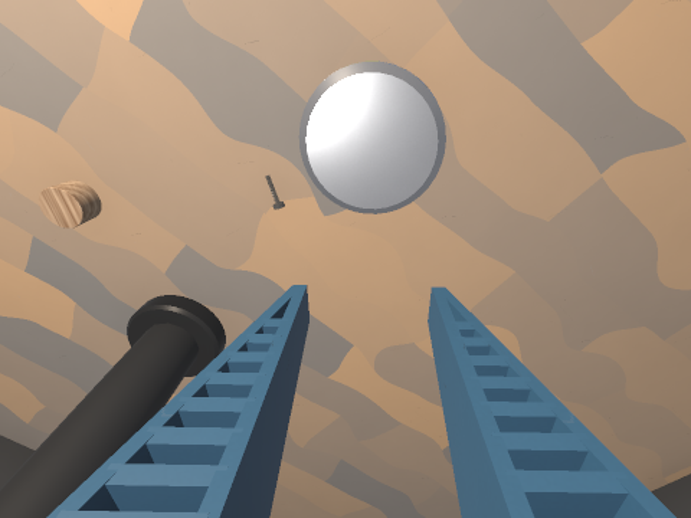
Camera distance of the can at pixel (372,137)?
It's 6.2 inches away.
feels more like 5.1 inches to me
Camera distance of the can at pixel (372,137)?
Roughly 6.2 inches from the viewpoint.
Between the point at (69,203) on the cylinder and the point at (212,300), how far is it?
Estimated: 5.3 inches.
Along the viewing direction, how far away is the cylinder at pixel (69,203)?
11.9 inches.
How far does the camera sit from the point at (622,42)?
It's about 9 inches away.
